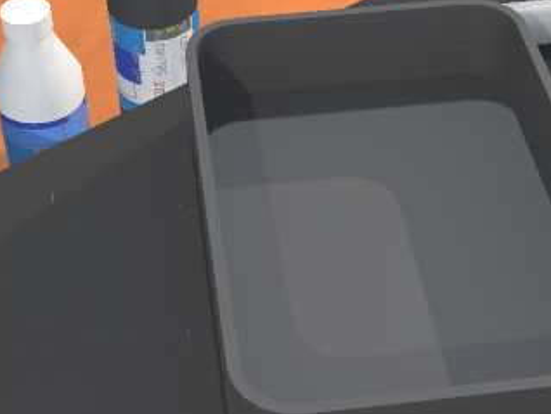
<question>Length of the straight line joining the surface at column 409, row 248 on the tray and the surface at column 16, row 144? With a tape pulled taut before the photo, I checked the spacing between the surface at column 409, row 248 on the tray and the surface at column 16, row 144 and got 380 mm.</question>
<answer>380 mm</answer>
